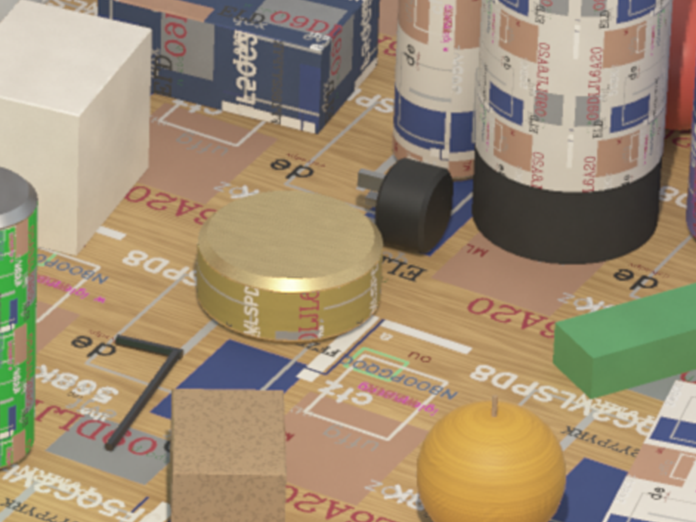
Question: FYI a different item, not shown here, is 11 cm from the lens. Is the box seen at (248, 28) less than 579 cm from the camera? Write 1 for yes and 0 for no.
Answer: 1

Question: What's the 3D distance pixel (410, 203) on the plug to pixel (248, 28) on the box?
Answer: 15 cm

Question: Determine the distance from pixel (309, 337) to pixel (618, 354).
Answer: 14 cm

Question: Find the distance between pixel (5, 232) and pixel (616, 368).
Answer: 31 cm

